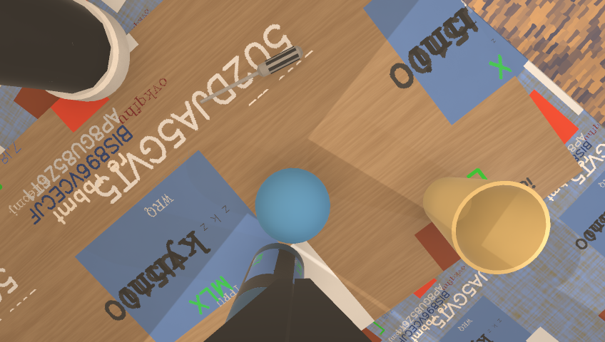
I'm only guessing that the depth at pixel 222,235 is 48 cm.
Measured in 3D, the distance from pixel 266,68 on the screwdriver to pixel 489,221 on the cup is 24.3 cm.
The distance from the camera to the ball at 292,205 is 23.7 cm.
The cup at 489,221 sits 26.9 cm from the camera.
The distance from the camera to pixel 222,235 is 31 cm.
